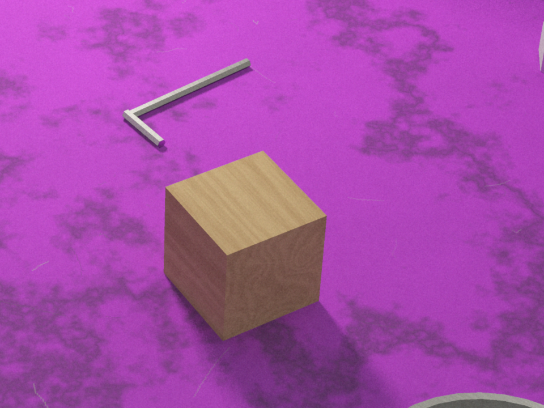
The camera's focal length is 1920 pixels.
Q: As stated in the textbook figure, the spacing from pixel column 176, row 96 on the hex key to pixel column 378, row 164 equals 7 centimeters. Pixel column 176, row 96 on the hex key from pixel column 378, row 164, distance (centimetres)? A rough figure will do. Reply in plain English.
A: Straight-line distance, pixel column 176, row 96 on the hex key to pixel column 378, row 164: 7 centimeters.
